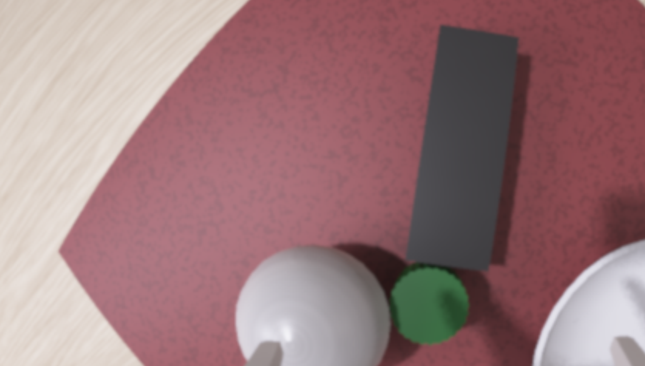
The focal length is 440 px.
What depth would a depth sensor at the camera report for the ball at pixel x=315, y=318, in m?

0.154m

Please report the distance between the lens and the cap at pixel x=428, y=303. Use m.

0.176m

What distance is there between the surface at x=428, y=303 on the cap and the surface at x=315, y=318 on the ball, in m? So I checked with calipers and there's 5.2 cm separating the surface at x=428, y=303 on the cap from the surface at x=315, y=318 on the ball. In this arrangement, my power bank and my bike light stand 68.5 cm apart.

0.052m

